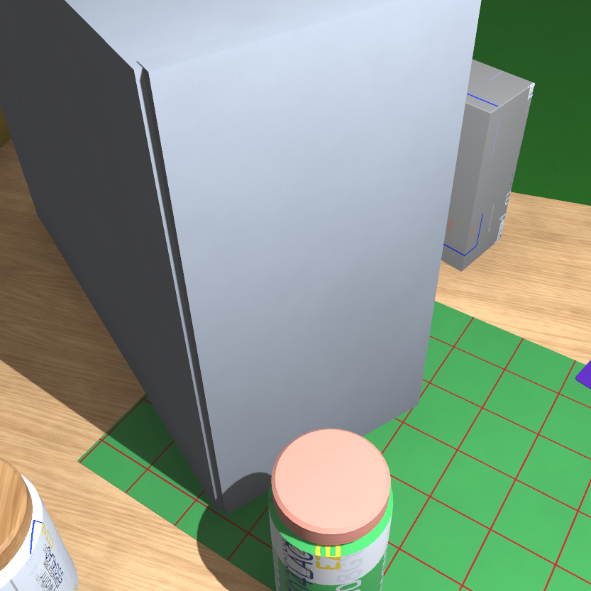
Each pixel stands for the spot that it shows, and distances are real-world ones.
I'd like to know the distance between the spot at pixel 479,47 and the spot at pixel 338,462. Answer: 88.8 inches
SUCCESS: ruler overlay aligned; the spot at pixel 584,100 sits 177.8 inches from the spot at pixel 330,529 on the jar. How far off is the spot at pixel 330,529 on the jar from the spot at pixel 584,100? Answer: 177.8 inches
